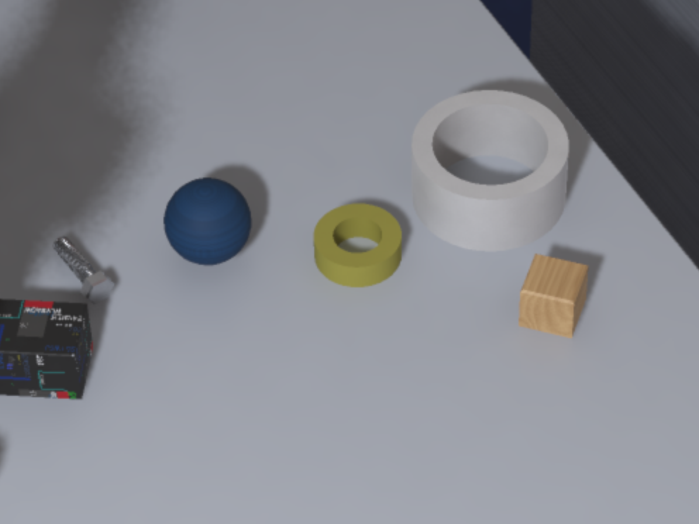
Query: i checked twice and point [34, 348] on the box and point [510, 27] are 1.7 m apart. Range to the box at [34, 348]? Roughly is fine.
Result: 1.9 m
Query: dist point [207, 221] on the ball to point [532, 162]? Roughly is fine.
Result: 0.3 m
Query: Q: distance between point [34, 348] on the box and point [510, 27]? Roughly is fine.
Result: 1.7 m
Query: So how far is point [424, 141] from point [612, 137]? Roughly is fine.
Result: 1.1 m
